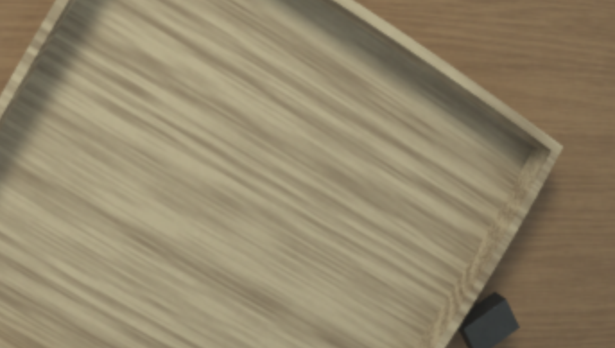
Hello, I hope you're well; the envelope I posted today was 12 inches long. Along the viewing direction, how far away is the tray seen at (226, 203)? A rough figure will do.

12 inches

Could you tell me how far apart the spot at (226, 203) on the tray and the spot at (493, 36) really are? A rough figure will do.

5 inches

